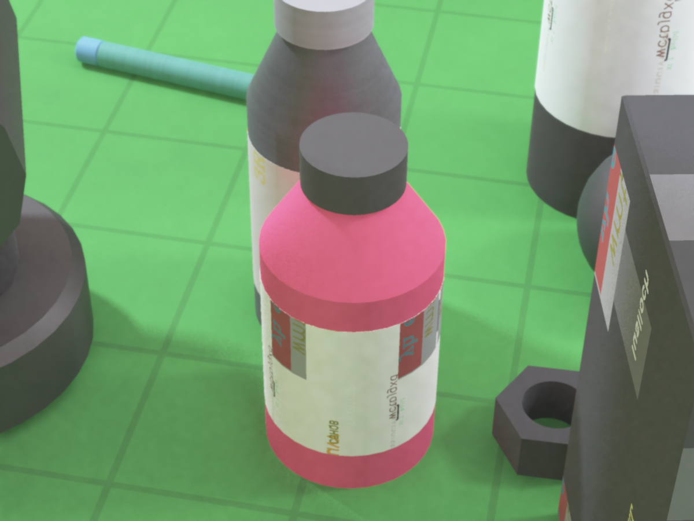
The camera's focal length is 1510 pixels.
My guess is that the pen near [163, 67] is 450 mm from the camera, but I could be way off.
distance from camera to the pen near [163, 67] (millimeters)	628
